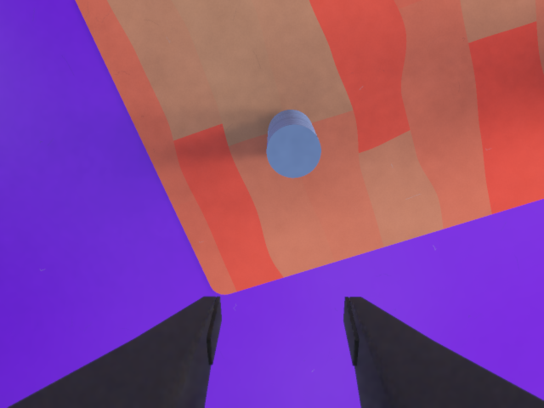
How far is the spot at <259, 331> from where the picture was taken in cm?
28.7
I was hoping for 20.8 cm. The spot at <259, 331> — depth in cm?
28.7
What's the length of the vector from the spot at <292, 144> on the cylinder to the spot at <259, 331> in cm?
14.8
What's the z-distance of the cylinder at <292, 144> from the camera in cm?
19.4
